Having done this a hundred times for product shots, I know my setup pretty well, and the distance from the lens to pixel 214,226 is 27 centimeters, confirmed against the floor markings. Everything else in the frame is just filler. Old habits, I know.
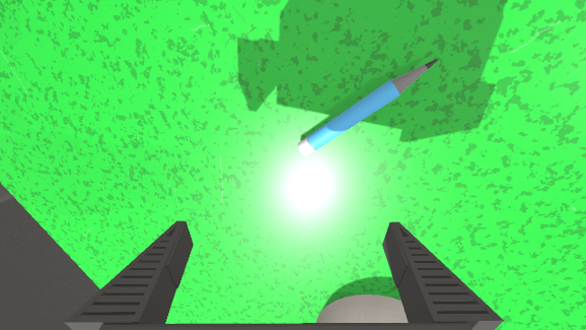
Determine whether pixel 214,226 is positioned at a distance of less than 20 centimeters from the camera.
No
